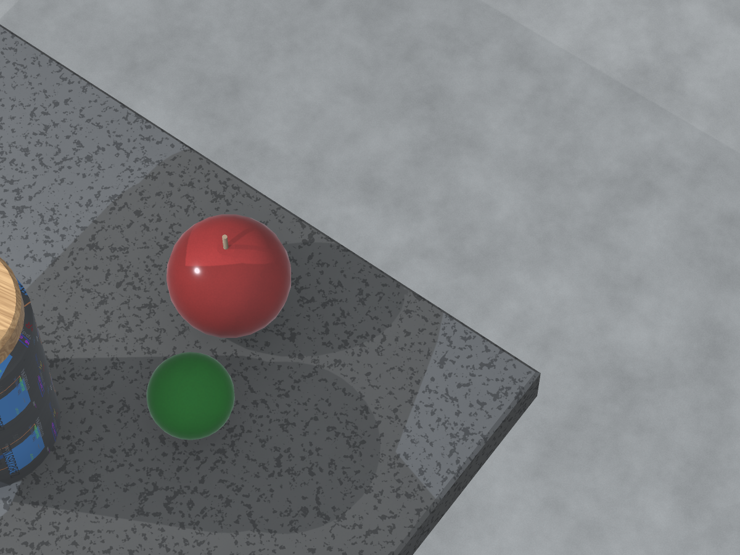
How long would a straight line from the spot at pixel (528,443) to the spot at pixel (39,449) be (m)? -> 0.871 metres
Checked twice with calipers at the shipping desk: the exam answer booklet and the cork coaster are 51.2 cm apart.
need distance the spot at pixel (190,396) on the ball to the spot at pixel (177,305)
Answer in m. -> 0.055 metres
